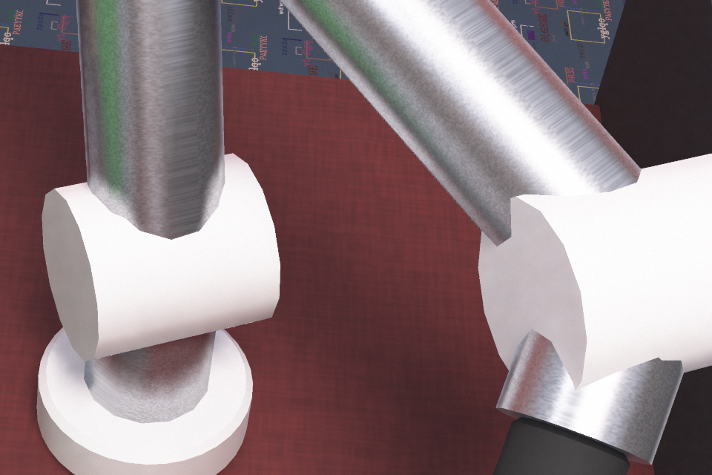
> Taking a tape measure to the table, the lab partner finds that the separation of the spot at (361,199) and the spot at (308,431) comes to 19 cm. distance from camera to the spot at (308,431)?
Around 108.4 cm
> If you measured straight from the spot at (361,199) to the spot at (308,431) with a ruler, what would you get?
19 cm
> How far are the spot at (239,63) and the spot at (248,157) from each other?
Around 144.9 cm
